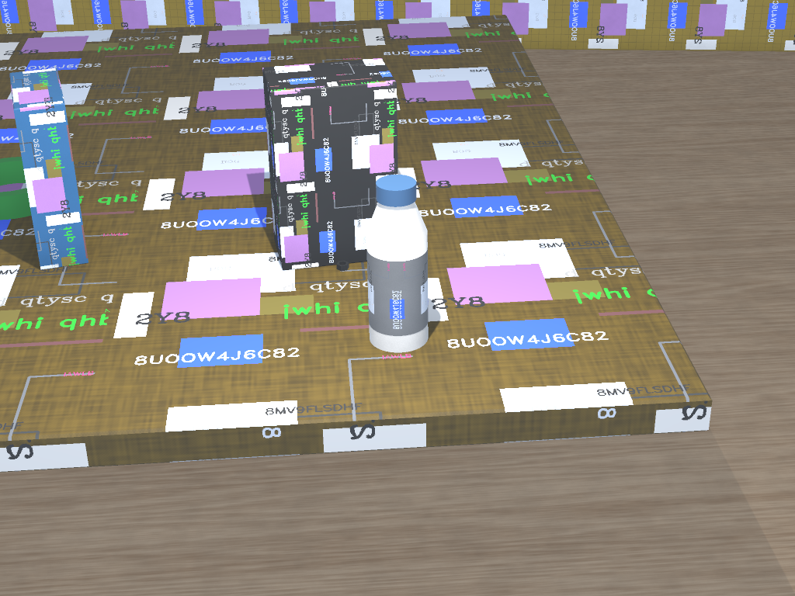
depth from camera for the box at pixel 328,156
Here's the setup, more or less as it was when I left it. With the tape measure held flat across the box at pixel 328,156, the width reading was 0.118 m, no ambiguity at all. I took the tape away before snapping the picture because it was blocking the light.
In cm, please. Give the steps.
Actual span ≈ 11.8 cm (your figure)
Edges: (270, 168), (397, 159)
Span in the image = √((397 − 270)² + (168 − 159)²) = 127 px
Focal length ≈ 1270 px
Depth = focal length × actual span ÷ span in the image = 1270 × 11.8 ÷ 127 = 118.0 cm
